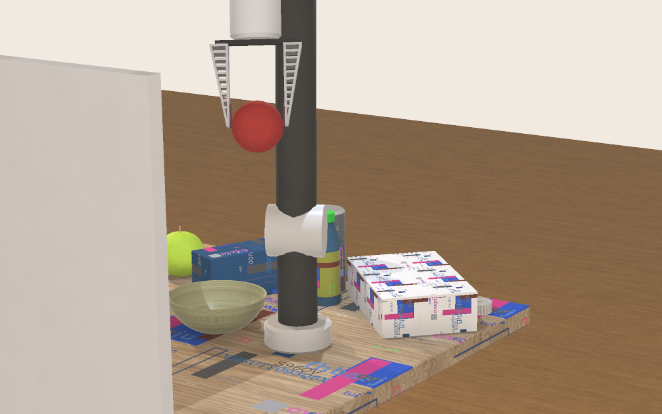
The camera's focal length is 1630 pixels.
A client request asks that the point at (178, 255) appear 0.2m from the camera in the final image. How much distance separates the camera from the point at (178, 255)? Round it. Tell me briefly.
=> Approximately 2.6m.
